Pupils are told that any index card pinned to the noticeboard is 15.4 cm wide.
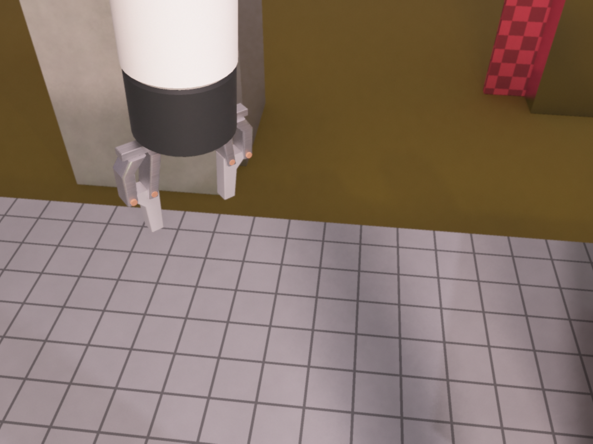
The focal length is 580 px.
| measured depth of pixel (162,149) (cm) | 35.7 |
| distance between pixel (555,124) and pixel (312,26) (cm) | 117.4 |
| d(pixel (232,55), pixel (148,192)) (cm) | 11.2 |
